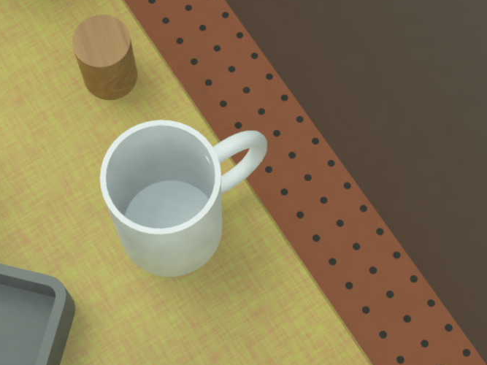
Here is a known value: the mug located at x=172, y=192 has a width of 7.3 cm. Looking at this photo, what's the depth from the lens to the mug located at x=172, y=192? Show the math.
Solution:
True size ≈ 7.3 cm (given)
Edges: (107, 152), (221, 211)
Size in pixels = √((221 − 107)² + (211 − 152)²) = 128 px
Focal length ≈ 990 px
Distance from the camera = focal length × true size / size in pixels = 990 × 7.3 / 128 = 56.5 cm
